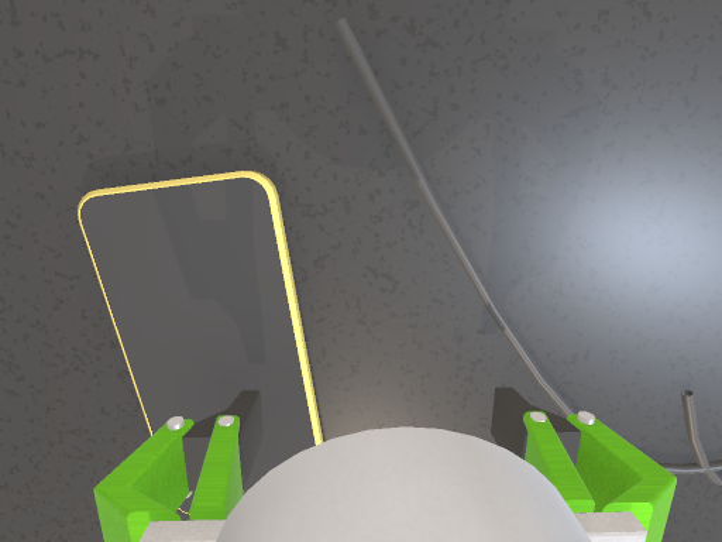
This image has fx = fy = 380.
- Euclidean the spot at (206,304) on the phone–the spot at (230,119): 6.7 cm
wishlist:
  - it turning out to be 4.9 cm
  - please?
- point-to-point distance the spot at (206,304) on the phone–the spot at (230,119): 6.7 cm
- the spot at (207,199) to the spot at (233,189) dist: 1 cm
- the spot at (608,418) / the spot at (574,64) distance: 14.4 cm
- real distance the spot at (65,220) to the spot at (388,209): 11.9 cm
